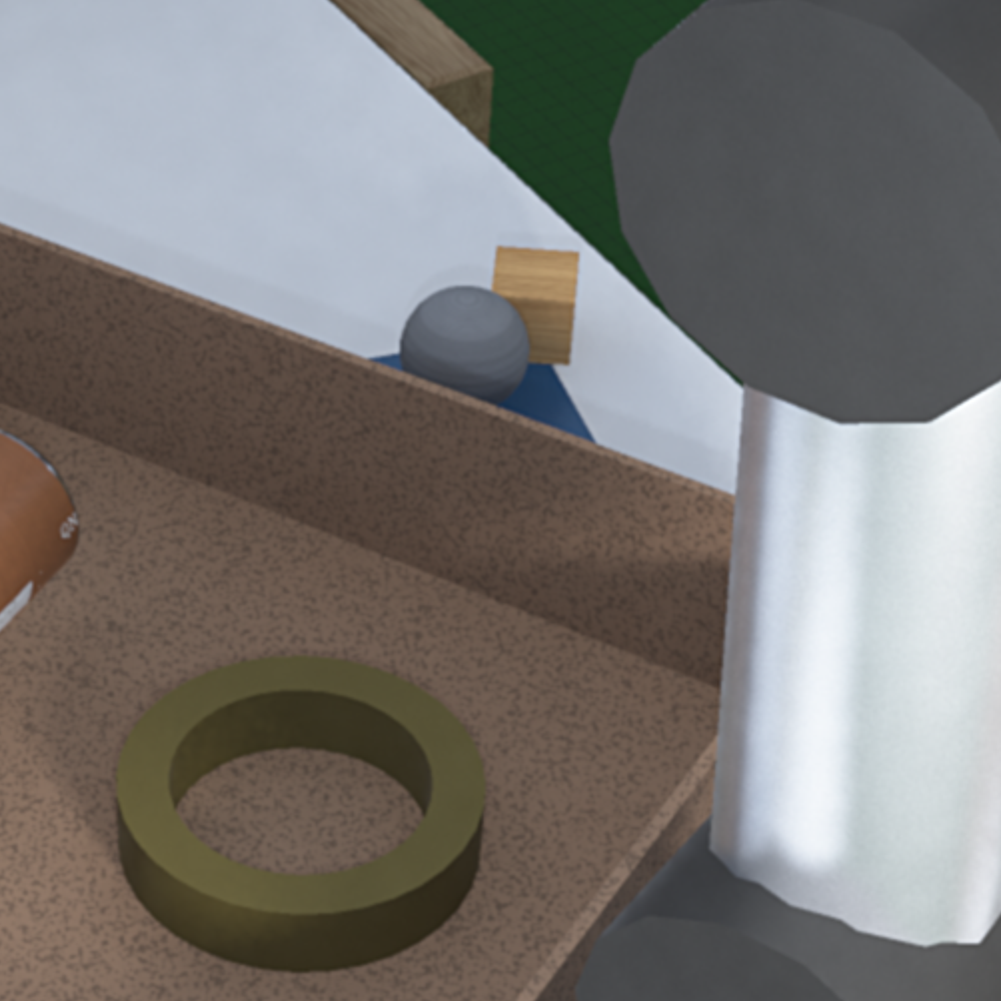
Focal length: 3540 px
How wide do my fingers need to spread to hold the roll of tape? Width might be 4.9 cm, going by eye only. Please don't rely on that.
10.3 cm
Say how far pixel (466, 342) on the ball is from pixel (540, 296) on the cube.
4.6 cm
